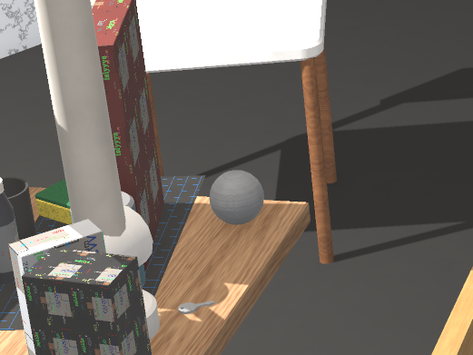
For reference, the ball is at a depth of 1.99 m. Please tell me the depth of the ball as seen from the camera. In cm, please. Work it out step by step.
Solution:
Depth = 199.0 cm (given)
So the depth is 199.0 cm.
